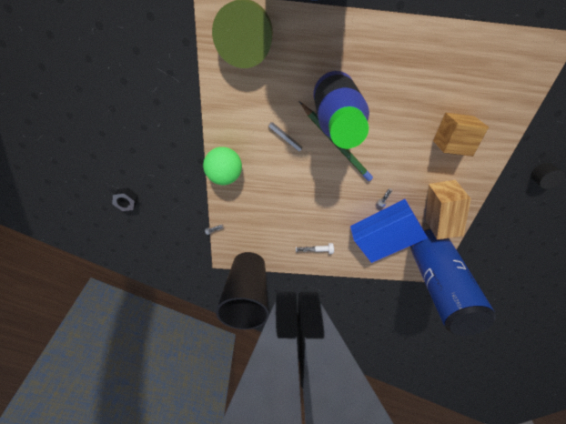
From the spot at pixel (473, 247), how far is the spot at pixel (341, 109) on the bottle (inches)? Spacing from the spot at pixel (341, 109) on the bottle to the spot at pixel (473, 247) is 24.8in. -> 24.8in
